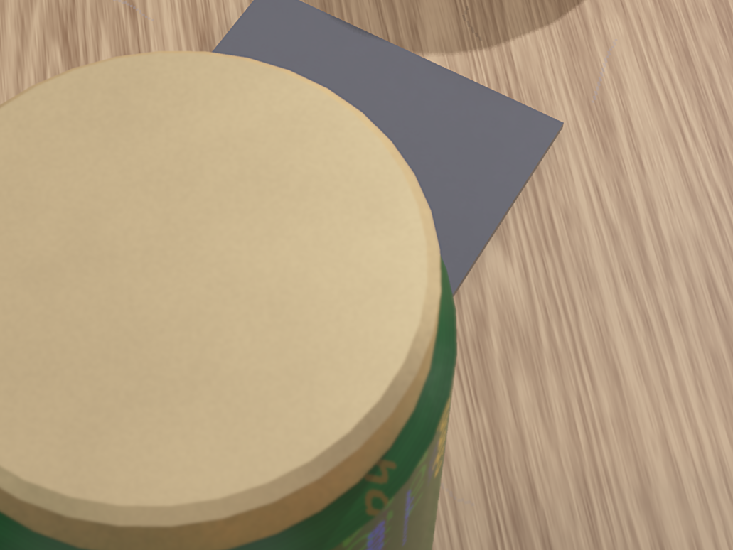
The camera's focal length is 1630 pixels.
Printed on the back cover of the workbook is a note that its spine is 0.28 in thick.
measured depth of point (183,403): 9 in.
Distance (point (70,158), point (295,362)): 2 in.
